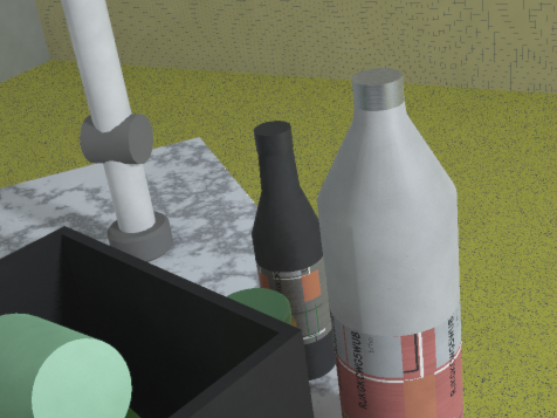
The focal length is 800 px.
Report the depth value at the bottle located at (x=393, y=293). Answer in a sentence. The z-distance from the camera to the bottle located at (x=393, y=293) is 49 cm.
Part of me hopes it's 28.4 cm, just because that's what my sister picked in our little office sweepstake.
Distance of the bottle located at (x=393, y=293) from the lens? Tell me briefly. The depth of the bottle located at (x=393, y=293) is 49 cm.
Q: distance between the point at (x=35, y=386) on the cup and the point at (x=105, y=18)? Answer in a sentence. The 3D distance between the point at (x=35, y=386) on the cup and the point at (x=105, y=18) comes to 49.2 cm.
